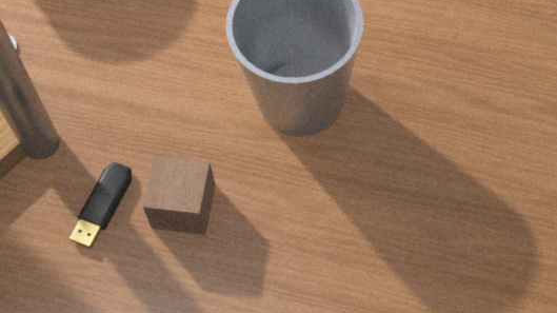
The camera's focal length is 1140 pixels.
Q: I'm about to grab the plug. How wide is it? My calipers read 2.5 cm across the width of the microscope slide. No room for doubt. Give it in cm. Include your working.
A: Depth ≈ 60.3 cm
Opposite edges: (88, 198), (113, 211)
Size in pixels = √((113 − 88)² + (211 − 198)²) = 28 px
Actual size = depth × size in pixels / focal length = 60.3 × 28 / 1140 = 1.5 cm
